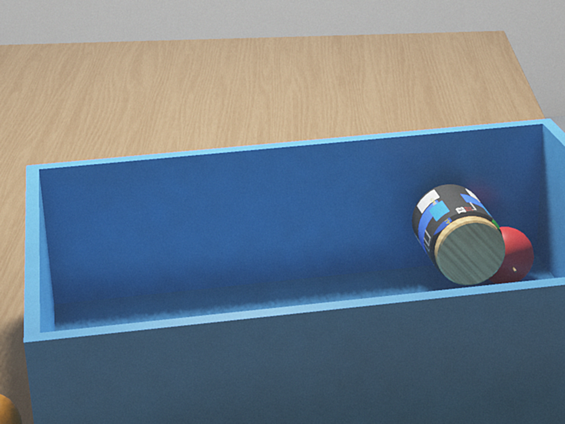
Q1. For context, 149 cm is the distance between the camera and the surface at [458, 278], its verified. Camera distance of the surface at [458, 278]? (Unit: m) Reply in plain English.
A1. The surface at [458, 278] is at a depth of 1.49 meters.

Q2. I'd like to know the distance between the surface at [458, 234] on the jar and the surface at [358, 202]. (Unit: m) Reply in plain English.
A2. Taking depth into account, the surface at [458, 234] on the jar and the surface at [358, 202] are 0.16 meters apart.

